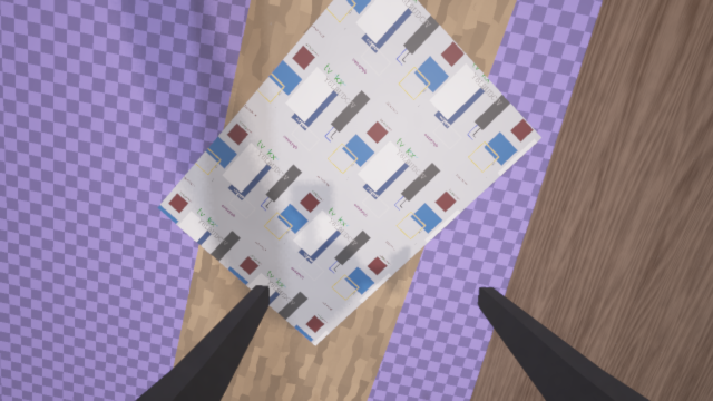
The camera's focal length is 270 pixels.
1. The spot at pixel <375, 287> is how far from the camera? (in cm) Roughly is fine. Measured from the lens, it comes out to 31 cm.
31 cm.
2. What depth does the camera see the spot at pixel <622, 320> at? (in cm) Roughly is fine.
That's 112 cm.
